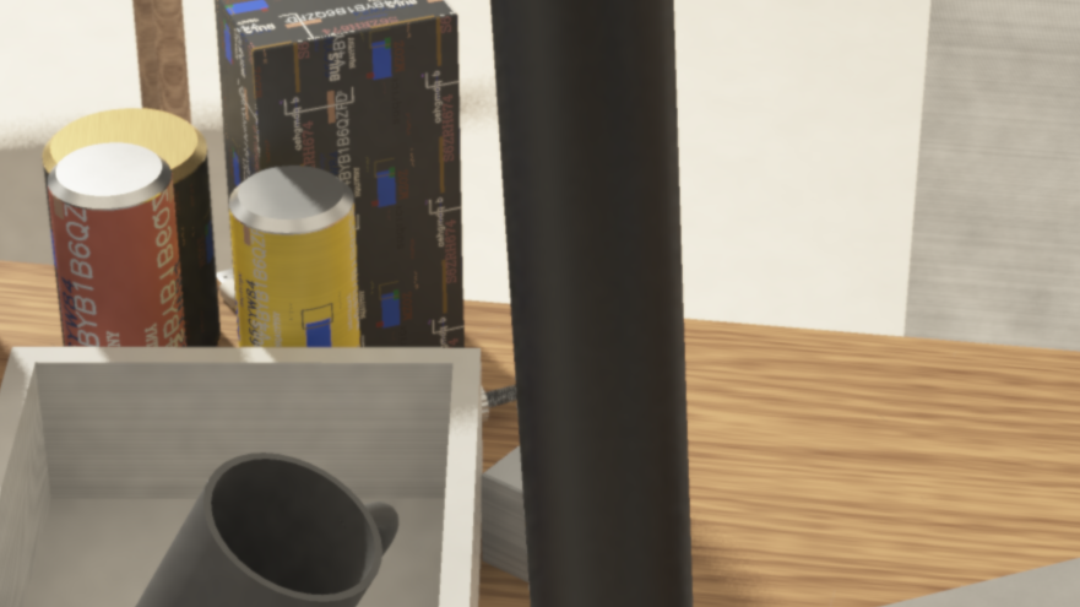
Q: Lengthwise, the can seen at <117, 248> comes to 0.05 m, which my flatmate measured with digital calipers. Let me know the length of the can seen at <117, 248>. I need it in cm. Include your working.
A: Physical size ≈ 5.0 cm, as given
No estimate is needed, so the answer is 5.0 cm.
